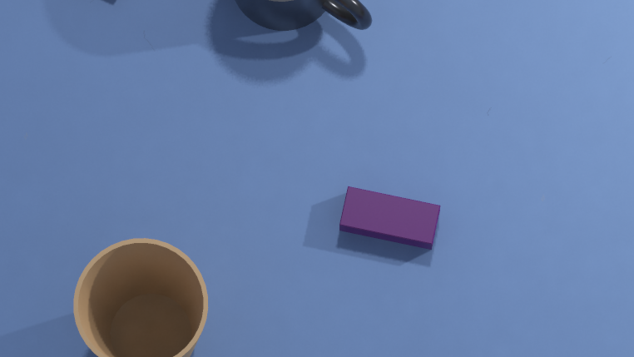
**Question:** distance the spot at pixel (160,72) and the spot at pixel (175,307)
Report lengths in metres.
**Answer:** I'd say 0.16 m.

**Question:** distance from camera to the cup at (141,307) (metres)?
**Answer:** 2.37 m or so.

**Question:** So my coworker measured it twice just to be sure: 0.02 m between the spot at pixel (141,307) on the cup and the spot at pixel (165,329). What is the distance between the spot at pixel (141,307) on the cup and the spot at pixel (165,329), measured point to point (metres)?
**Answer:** 0.02 m, going by the figure you gave.

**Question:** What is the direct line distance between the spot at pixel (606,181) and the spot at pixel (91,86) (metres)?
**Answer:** Straight line: 0.32 m.

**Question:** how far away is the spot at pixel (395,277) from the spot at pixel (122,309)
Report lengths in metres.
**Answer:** I get 0.17 m.

